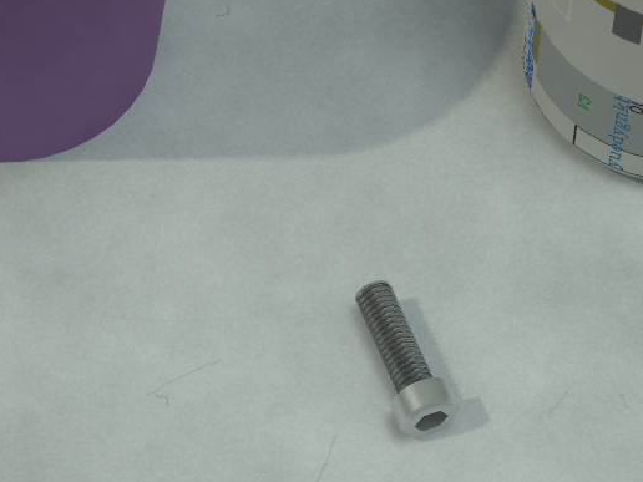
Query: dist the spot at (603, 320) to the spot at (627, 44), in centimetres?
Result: 5.8 cm
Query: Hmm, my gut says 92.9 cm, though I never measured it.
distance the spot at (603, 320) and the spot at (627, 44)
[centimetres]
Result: 5.8 cm
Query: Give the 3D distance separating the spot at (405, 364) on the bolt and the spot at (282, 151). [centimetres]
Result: 6.3 cm
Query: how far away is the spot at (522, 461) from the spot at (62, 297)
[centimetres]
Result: 10 cm
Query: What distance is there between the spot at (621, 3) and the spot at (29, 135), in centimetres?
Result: 12.7 cm
